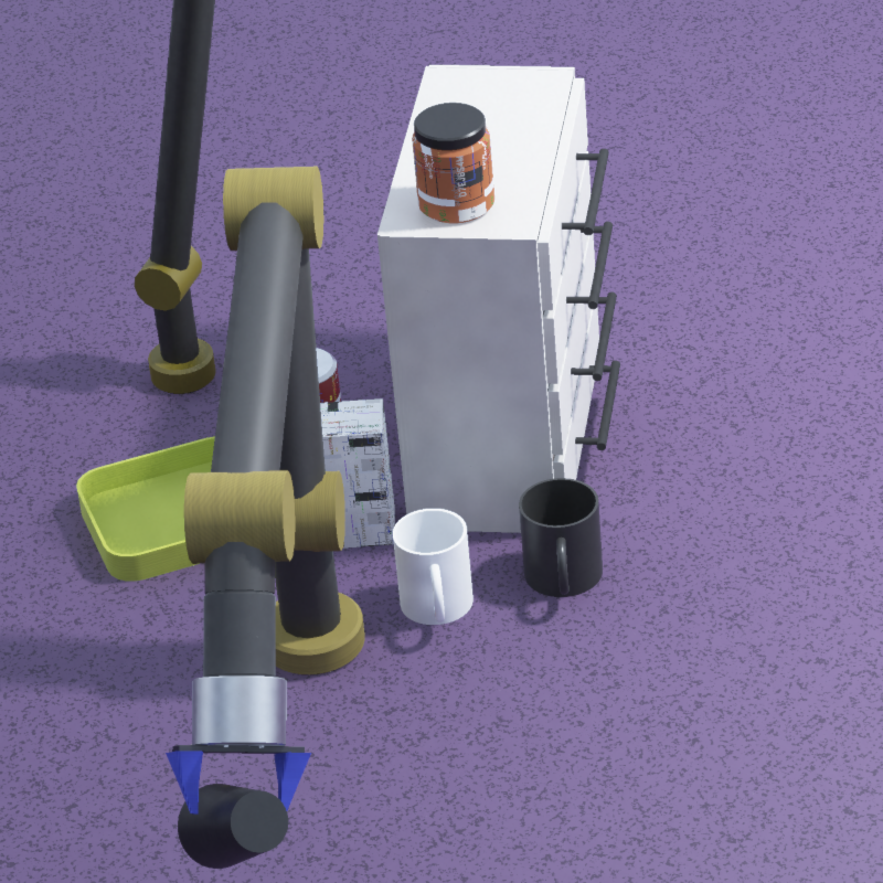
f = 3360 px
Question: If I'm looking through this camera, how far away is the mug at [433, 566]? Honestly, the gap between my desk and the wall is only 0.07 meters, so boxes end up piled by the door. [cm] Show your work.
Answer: True size ~ 7.7 cm
Edge pixels: (397, 570), (469, 563)
Size in the image = sqrt((469 - 397)**2 + (570 - 563)**2) = 72 px
Distance from the camera = focal length * true size / size in the image = 3360 * 7.7 / 72 = 359.3 cm
